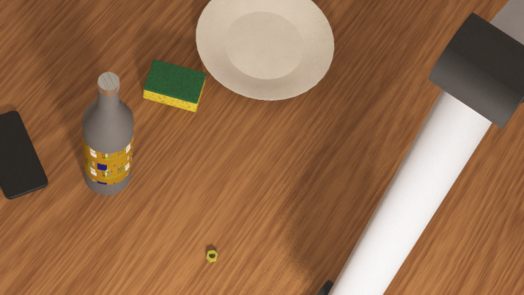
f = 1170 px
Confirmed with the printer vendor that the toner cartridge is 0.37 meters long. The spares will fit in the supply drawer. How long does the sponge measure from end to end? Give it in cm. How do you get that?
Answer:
Distance from the camera: about 195.6 cm
Opposite edges: (147, 77), (202, 93)
Size in the image = sqrt((202 - 147)^2 + (93 - 77)^2) = 57 px
Physical size = distance from the camera * size in the image / focal length = 195.6 * 57 / 1170 = 9.5 cm
